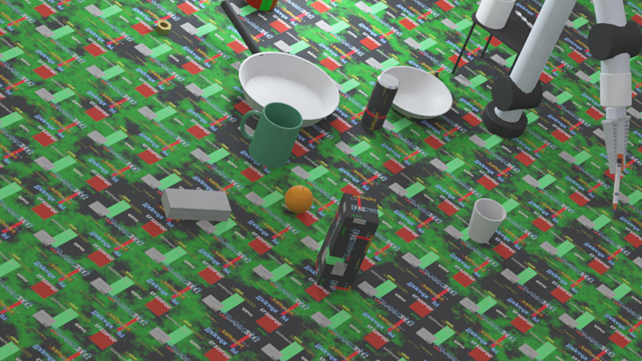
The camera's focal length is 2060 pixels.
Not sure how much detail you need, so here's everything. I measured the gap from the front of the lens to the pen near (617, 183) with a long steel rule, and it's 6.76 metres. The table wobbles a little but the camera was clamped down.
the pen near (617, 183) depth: 6.76 metres
